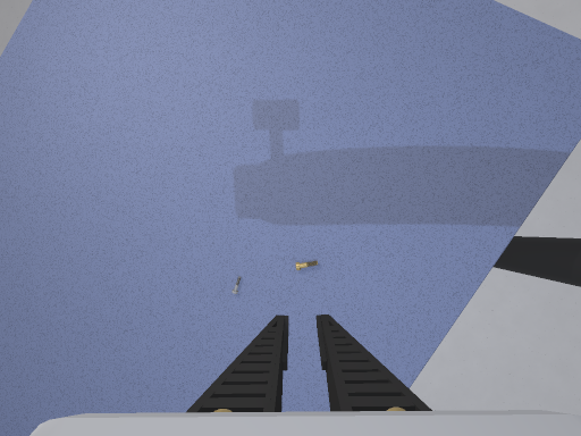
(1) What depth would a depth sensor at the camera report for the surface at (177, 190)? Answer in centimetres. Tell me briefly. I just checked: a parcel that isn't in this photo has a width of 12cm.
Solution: The depth of the surface at (177, 190) is 45cm.
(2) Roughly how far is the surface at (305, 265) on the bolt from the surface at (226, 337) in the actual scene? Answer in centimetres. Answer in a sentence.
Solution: Taking depth into account, the surface at (305, 265) on the bolt and the surface at (226, 337) are 18cm apart.
